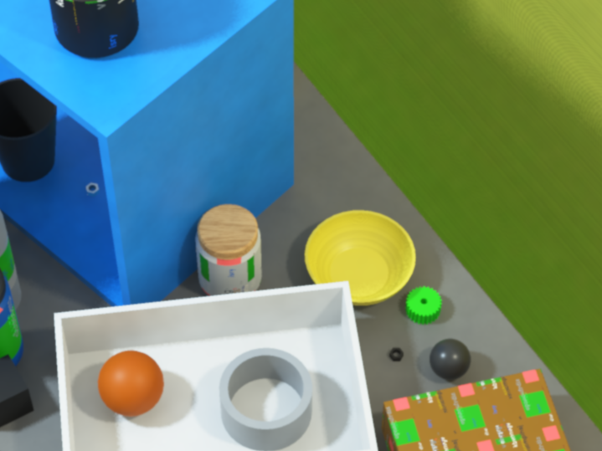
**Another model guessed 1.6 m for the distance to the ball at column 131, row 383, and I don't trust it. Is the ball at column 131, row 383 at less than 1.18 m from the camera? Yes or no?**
No

